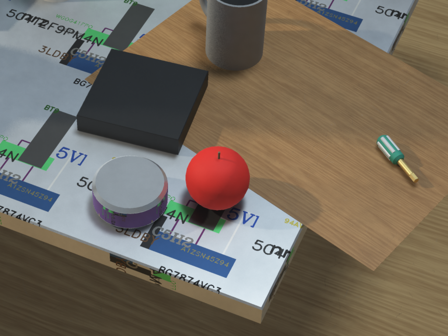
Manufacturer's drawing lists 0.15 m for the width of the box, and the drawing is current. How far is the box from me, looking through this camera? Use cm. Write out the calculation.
True size ≈ 15.0 cm (your figure)
Edges: (91, 87), (195, 113)
Apparent size = sqrt((195 - 91)^2 + (113 - 87)^2) = 107 px
Focal length ≈ 1190 px
Depth = focal length * true size / apparent size = 1190 * 15.0 / 107 = 166.8 cm
